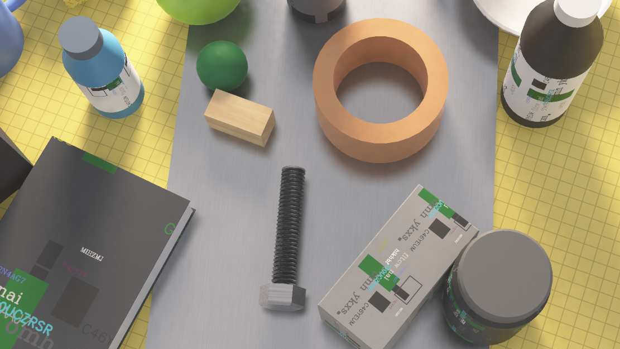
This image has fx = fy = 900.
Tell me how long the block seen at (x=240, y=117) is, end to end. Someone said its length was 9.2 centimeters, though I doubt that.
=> Roughly 5.5 centimeters
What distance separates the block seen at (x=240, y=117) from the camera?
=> Roughly 73.3 centimeters
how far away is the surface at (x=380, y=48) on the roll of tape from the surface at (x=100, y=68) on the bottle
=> Roughly 22.6 centimeters
